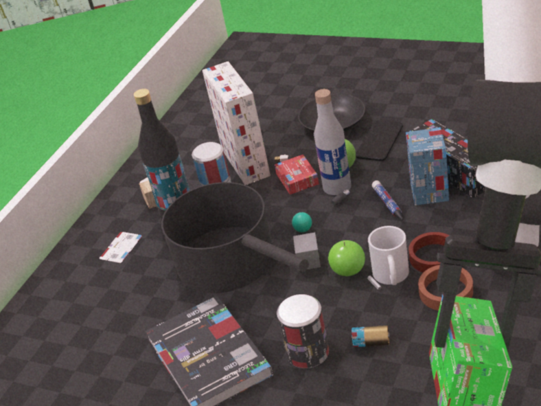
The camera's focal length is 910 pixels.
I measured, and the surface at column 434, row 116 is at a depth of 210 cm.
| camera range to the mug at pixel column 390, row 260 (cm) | 163 |
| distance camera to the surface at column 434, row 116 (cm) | 210 |
